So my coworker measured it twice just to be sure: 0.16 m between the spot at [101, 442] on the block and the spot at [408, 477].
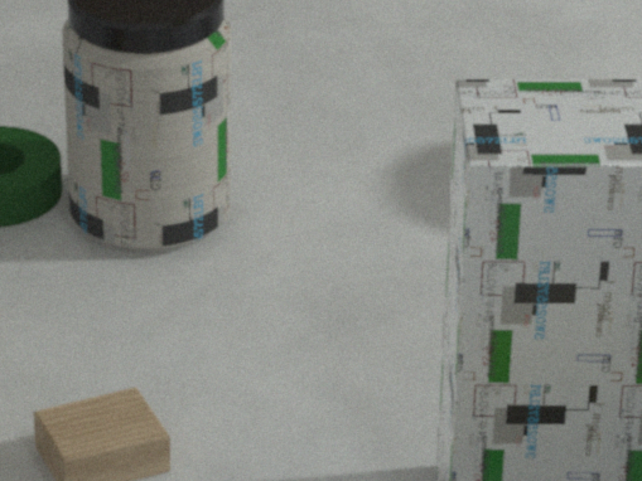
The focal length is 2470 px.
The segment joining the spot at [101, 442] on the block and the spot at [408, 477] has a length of 0.16 m.
